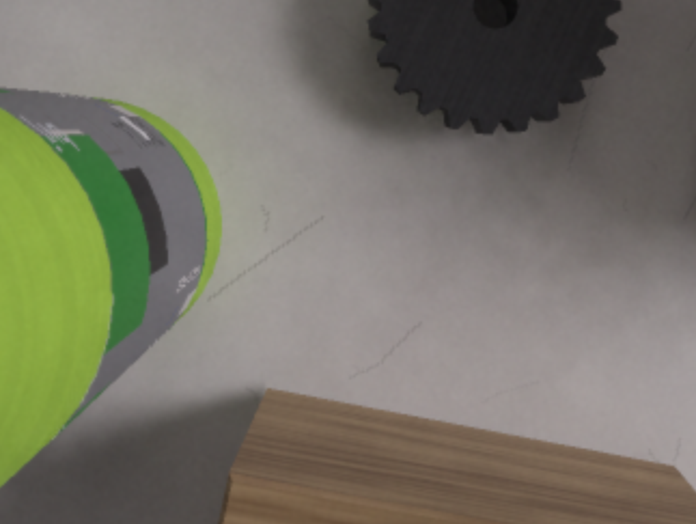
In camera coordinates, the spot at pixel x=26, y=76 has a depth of 0.176 meters.
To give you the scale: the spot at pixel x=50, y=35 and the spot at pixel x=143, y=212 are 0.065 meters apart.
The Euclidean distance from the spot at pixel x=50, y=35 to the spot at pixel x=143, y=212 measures 0.065 meters.
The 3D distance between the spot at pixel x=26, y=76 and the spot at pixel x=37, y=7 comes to 0.012 meters.
